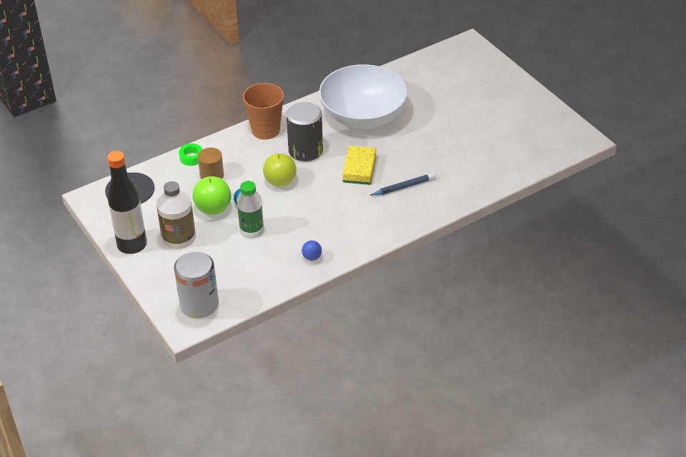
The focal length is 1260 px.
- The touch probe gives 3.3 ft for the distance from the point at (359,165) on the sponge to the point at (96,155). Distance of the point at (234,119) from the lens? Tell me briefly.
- 9.3 ft from the camera.
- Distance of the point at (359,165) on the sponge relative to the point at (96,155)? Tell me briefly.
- 3.3 ft
